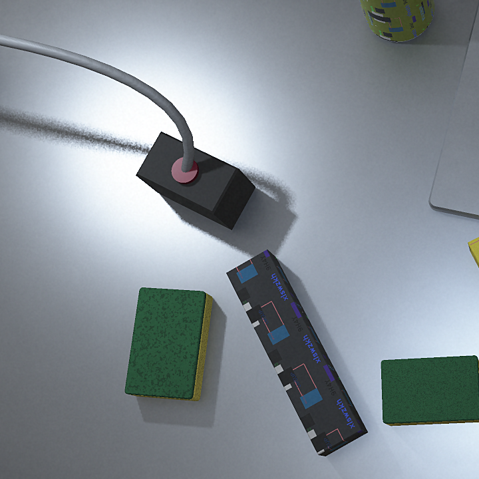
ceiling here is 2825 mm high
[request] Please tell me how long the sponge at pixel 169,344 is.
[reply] ~107 mm
